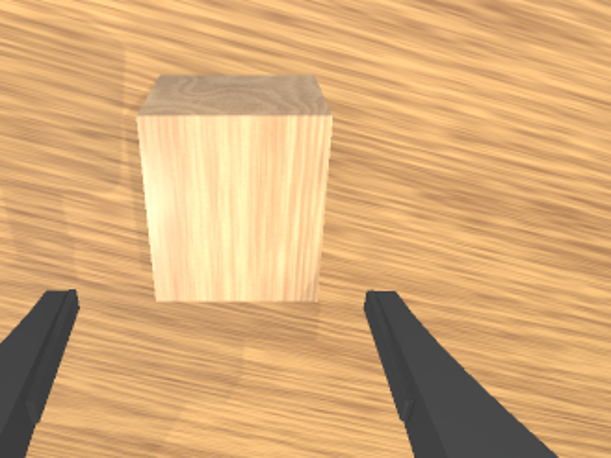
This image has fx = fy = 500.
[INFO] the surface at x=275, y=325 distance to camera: 210 millimeters.
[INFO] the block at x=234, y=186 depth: 131 millimeters.
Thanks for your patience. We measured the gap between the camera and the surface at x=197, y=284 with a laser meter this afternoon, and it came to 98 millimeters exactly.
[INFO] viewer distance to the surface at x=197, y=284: 98 millimeters.
